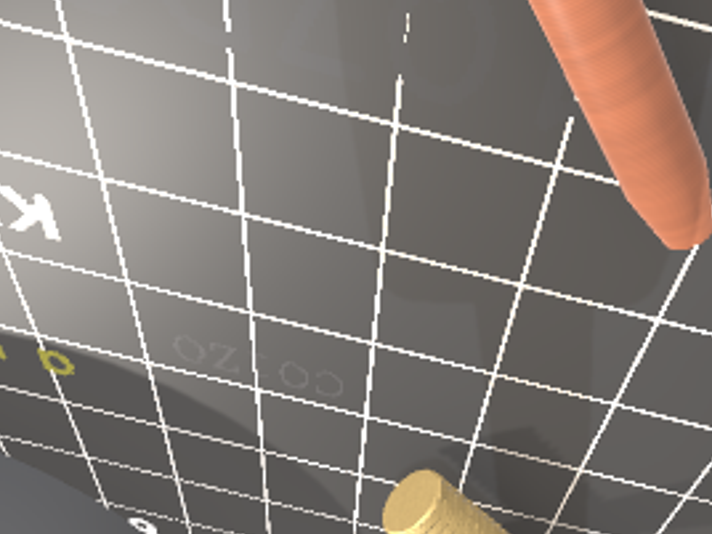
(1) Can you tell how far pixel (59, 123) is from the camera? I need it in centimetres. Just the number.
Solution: 9.4
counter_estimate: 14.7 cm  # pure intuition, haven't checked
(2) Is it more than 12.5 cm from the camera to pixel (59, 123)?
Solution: no
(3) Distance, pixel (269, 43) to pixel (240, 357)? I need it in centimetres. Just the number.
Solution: 5
